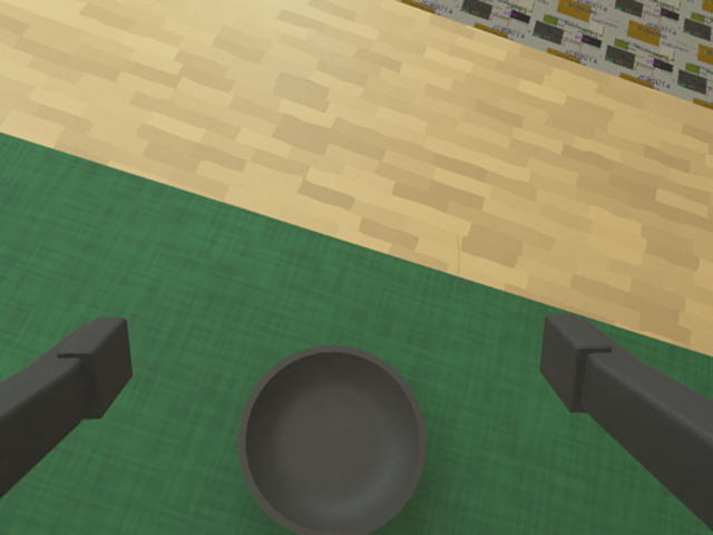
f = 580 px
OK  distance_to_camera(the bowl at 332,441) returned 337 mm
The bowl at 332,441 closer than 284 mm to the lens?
No.

